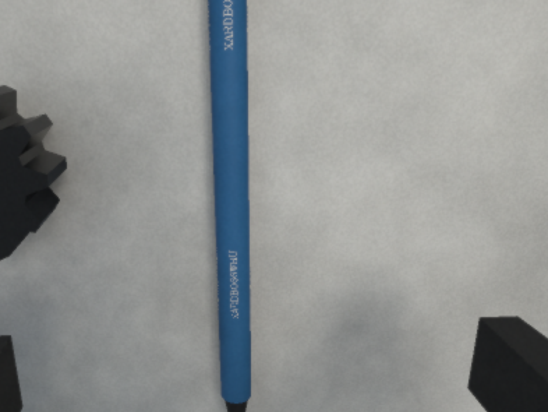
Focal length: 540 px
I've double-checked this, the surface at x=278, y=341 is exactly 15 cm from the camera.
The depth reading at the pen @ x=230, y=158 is 12.4 cm.
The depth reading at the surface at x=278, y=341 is 15 cm.
